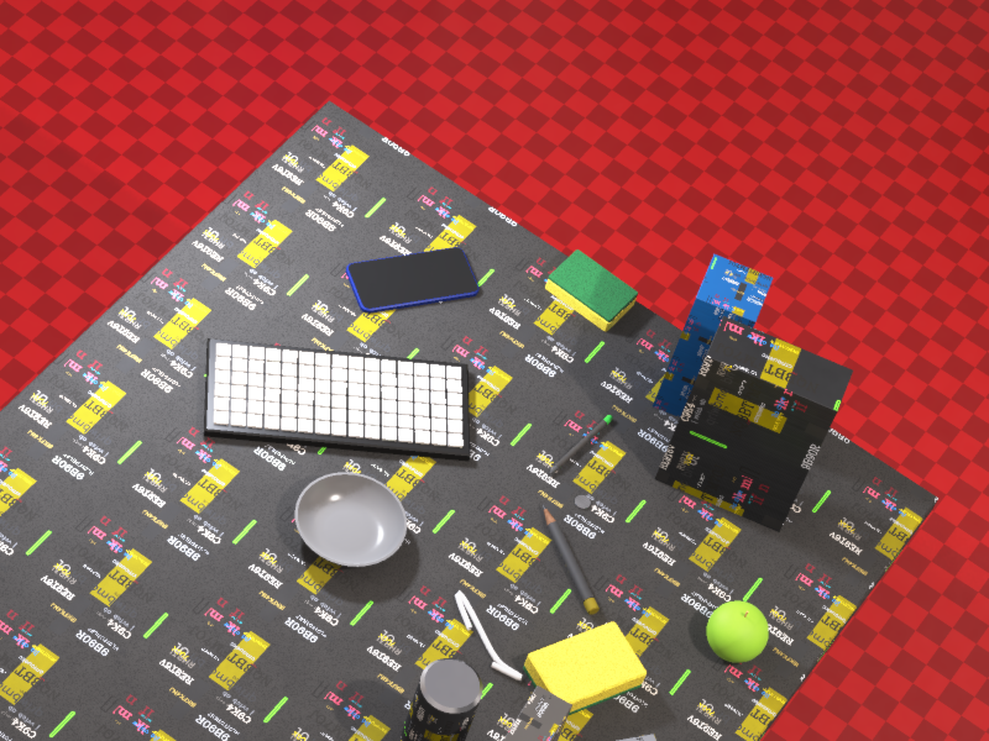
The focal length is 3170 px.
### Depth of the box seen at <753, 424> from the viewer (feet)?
Somewhere near 11.4 feet.

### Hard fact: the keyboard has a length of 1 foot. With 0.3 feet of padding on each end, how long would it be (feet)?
That would be 1.6 feet.

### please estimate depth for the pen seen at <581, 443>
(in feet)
12 feet from the camera.

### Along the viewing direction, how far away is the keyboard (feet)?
That's 11.9 feet.

